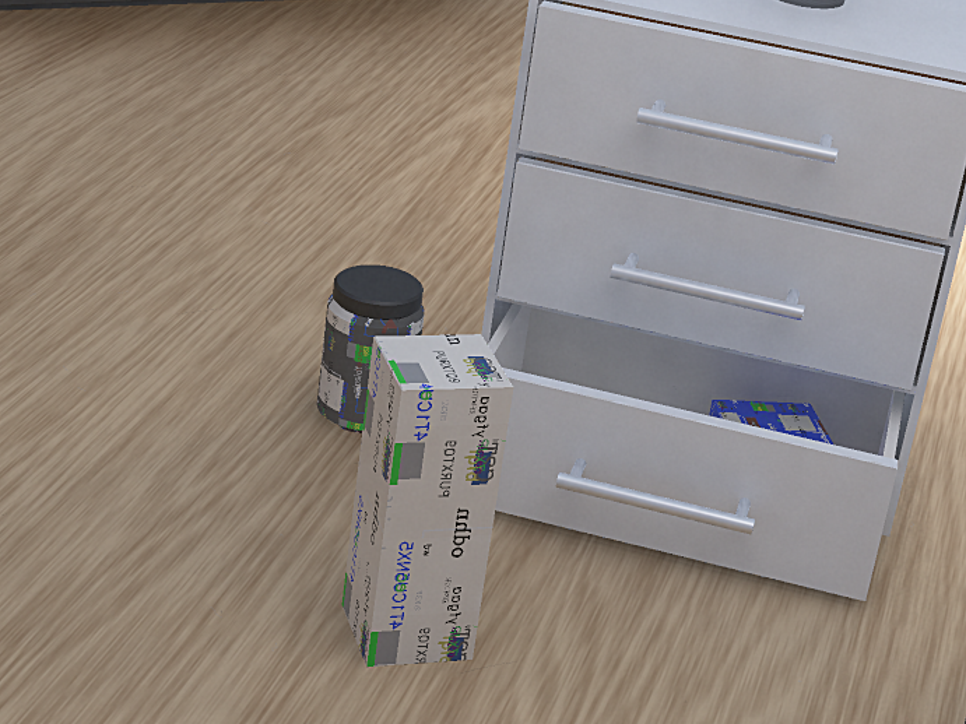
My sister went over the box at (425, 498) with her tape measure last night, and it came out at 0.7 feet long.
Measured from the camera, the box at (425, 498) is 4.3 feet away.
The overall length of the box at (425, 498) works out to 0.7 feet.
